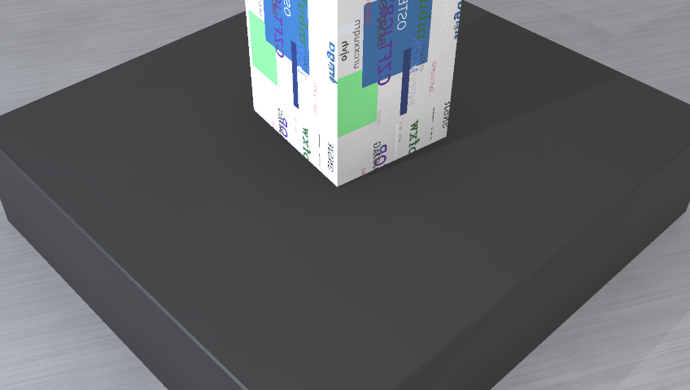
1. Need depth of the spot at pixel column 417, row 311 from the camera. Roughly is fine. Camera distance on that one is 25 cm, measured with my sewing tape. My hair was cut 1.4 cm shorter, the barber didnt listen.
The camera is 25 cm from the spot at pixel column 417, row 311.
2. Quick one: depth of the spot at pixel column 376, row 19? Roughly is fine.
Depth: 26 cm.
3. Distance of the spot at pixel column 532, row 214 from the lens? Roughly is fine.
That's 28 cm.
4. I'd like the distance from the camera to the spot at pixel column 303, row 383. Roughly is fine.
It's 23 cm away.
